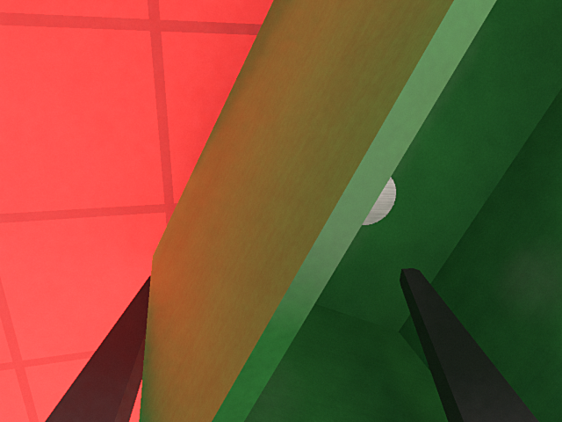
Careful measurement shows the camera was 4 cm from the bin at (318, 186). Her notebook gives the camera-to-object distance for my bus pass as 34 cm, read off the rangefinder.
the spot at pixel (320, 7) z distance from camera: 6 cm
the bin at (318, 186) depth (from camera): 4 cm
